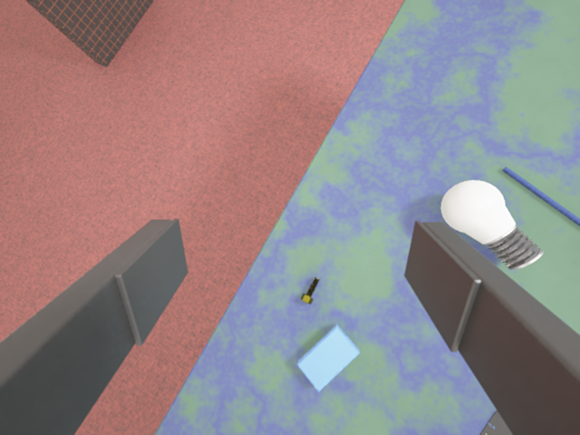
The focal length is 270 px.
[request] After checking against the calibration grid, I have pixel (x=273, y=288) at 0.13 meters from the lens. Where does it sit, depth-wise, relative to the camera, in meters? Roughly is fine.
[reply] 0.13 meters
